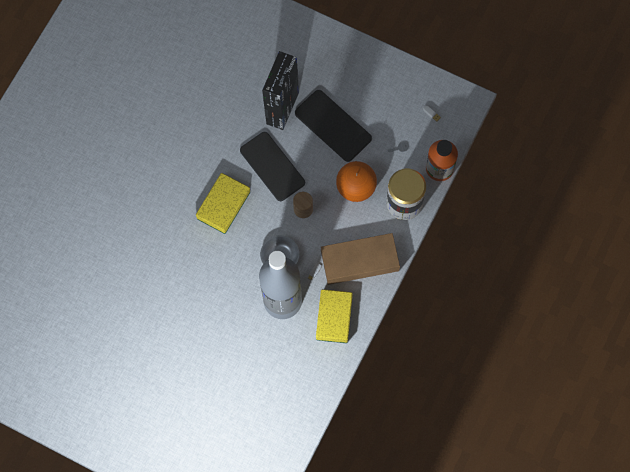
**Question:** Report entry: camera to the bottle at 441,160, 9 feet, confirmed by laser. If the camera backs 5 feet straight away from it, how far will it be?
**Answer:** 14 feet

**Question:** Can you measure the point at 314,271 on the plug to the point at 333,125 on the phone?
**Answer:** Approx. 1 foot

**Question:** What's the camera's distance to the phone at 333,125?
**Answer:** Approx. 9.4 feet

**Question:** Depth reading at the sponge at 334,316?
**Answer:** Approx. 8.9 feet

